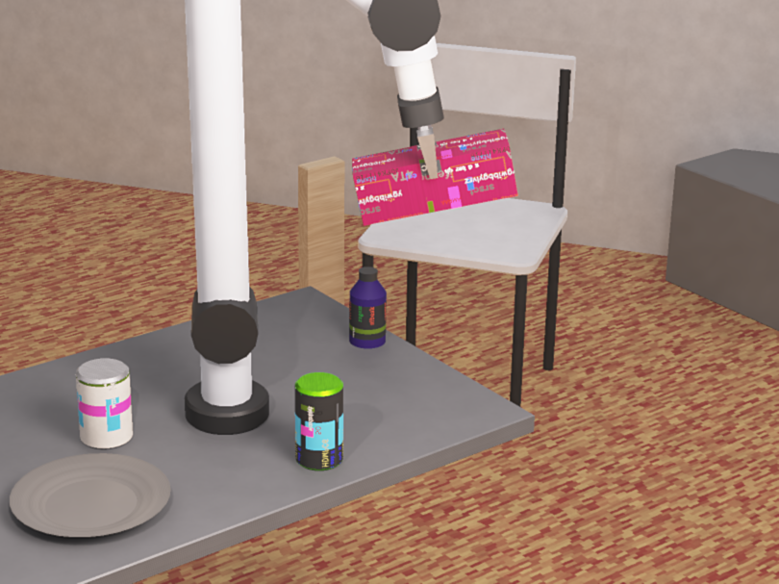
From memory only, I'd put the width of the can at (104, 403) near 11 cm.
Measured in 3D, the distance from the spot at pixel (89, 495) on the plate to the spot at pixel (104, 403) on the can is 14 cm.
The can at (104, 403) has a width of 7 cm.
